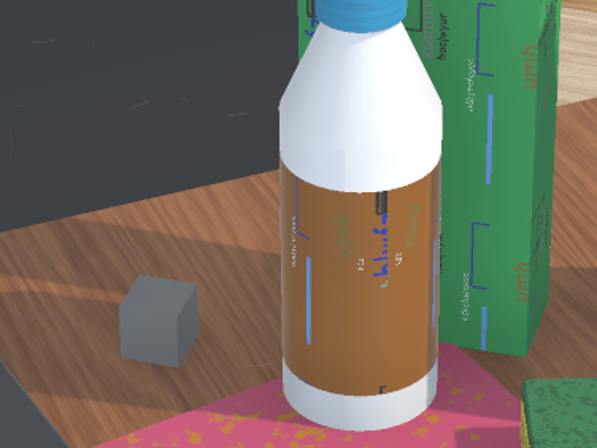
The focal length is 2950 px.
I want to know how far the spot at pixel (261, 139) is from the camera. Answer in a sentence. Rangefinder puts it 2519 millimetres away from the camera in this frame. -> The distance between the lens and the spot at pixel (261, 139) is 2519 millimetres.
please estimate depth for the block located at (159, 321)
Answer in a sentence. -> Along the camera's viewing axis, the block located at (159, 321) is 1048 millimetres out.
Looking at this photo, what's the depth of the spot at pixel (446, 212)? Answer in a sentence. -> The spot at pixel (446, 212) is at a depth of 1035 millimetres.
